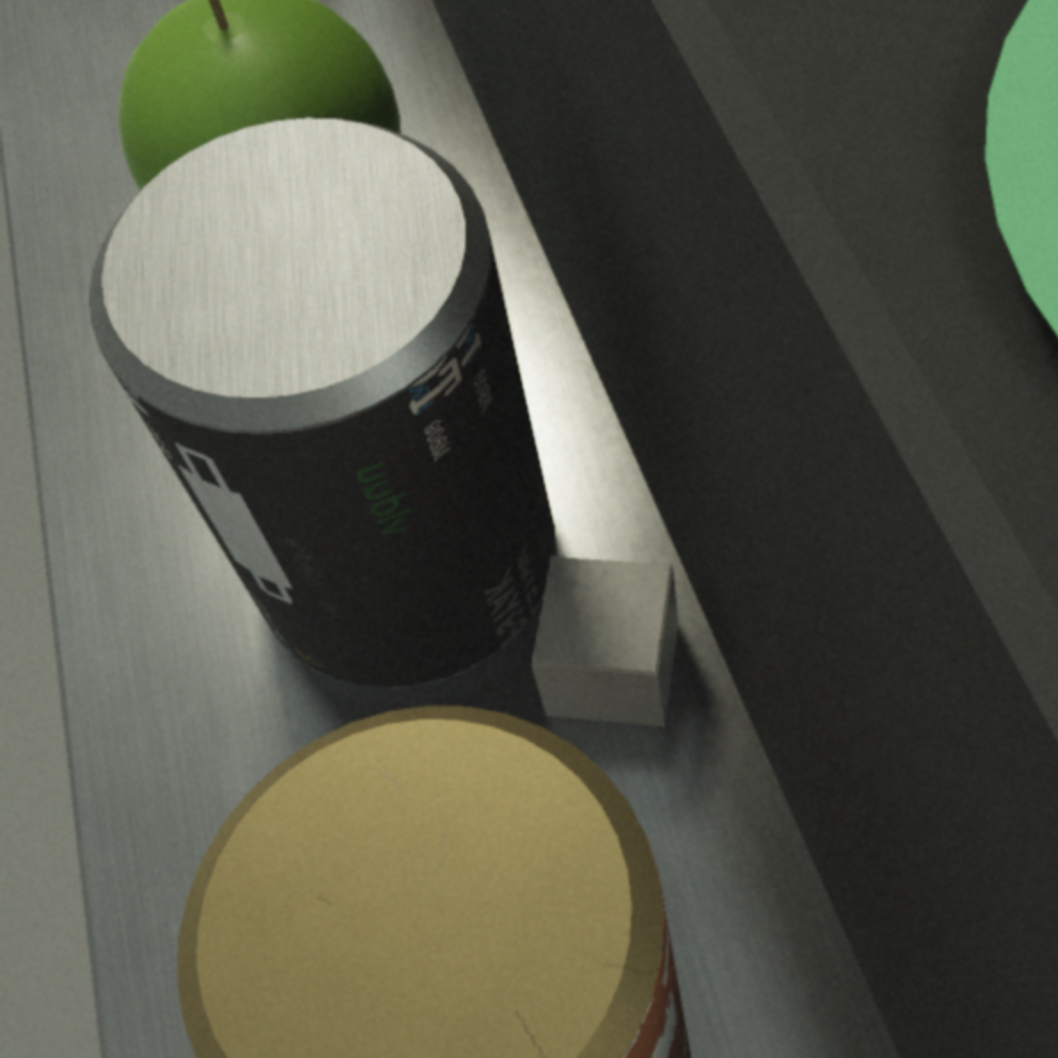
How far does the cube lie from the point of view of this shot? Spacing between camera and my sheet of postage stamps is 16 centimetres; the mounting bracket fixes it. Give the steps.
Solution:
True size ≈ 3.1 cm
Endpoints: (536, 634), (674, 646)
Size in pixels = √((674 − 536)² + (646 − 634)²) = 139 px
Focal length ≈ 1490 px
Distance from the camera = focal length × true size ÷ size in pixels = 1490 × 3.1 ÷ 139 = 33.2 cm
